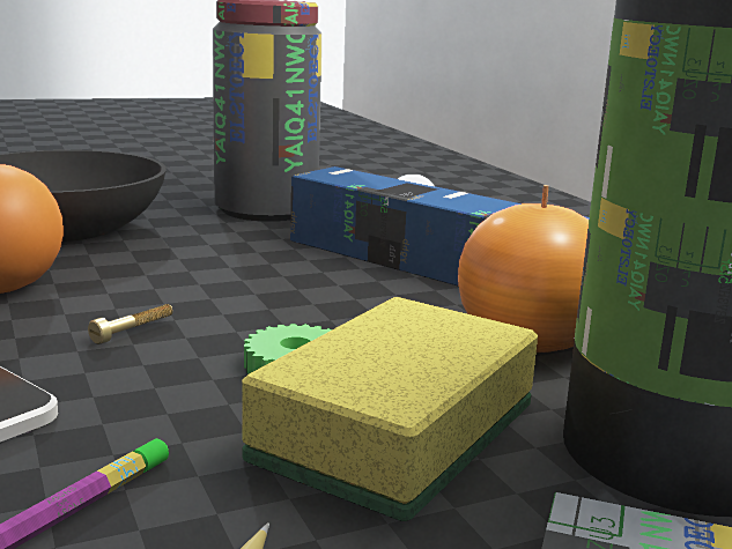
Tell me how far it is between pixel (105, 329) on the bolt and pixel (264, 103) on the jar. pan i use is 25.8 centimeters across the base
Around 23.9 centimeters, point to point.
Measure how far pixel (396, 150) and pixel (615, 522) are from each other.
Estimated: 66.9 centimeters.
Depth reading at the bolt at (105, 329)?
About 40.4 centimeters from the camera.
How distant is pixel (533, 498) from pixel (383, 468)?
approx 5.6 centimeters
